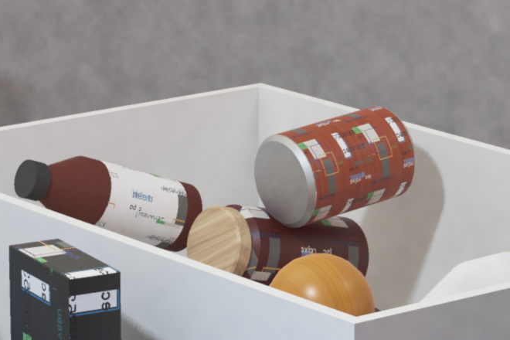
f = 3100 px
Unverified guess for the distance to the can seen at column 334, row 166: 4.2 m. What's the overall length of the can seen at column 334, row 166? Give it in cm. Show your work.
Distance from the camera ≈ 241.6 cm
Edges: (257, 189), (413, 144)
Apparent size = √((413 − 257)² + (189 − 144)²) = 162 px
Physical size = distance from the camera × apparent size / focal length = 241.6 × 162 / 3100 = 12.6 cm
